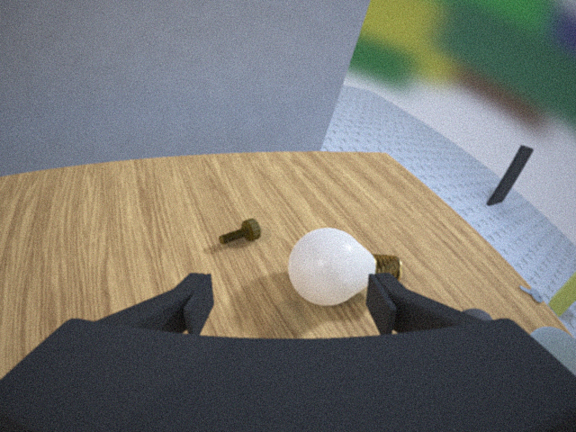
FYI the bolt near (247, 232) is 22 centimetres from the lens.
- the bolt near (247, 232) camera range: 22 centimetres
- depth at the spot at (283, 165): 34 centimetres
